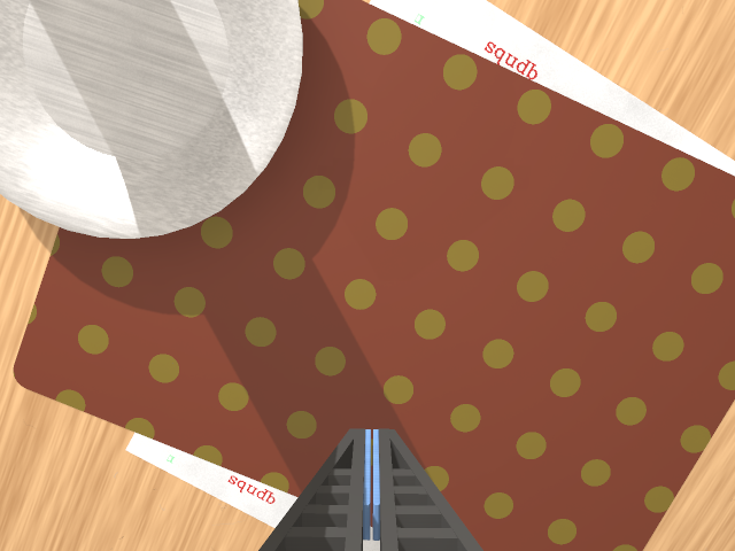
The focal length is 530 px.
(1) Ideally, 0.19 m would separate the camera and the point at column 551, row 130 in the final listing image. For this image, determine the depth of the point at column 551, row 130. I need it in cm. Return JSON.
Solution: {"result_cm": 26.1}
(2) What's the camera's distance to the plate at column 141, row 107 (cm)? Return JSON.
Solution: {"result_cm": 25.6}
